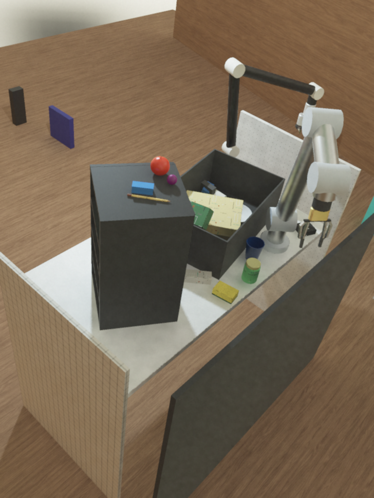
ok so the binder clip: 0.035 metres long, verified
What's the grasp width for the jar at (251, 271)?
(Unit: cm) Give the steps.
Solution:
Depth ≈ 212.7 cm
Edge pixels: (243, 268), (258, 272)
Size in pixels = √((258 − 243)² + (272 − 268)²) = 16 px
Focal length ≈ 500 px
True size = depth × size in pixels ÷ focal length = 212.7 × 16 ÷ 500 = 6.8 cm
